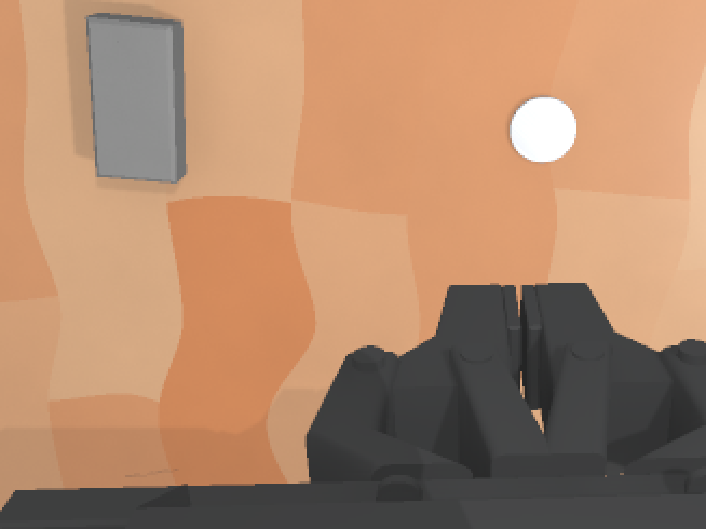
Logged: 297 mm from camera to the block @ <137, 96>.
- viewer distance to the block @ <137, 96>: 297 mm
